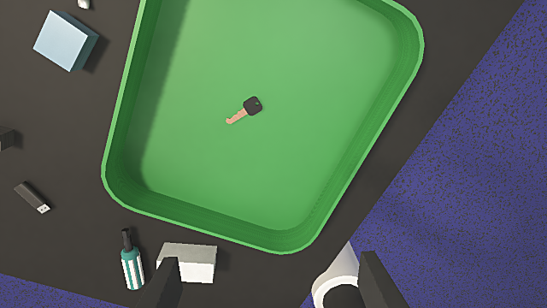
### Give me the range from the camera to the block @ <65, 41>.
27 cm

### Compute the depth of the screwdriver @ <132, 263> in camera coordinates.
38 cm

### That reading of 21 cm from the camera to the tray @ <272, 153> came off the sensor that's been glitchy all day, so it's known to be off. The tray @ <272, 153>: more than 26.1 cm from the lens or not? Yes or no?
Yes

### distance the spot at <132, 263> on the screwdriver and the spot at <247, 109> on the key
26 cm

